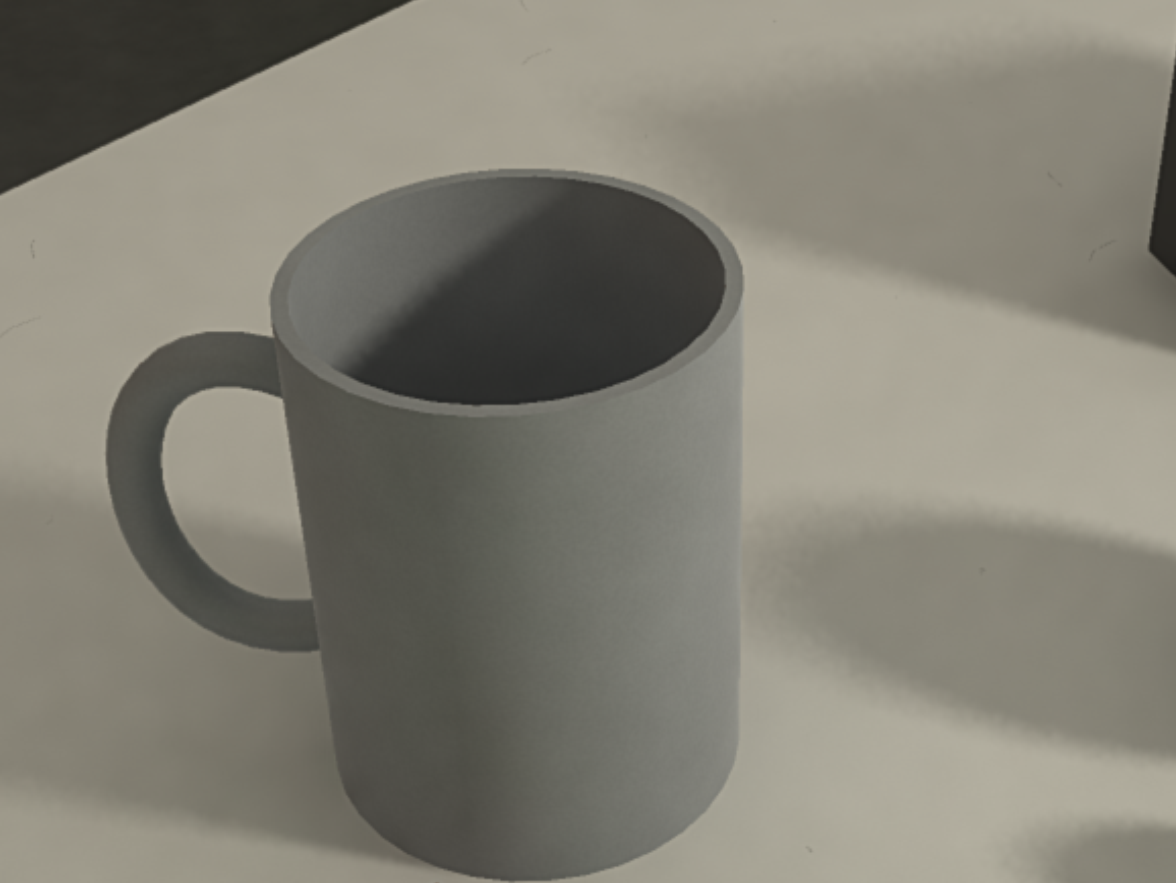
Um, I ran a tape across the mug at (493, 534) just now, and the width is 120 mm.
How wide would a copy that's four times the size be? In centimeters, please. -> That comes to 48 centimetres.
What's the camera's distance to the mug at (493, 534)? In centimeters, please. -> 33.9 centimetres from the camera.
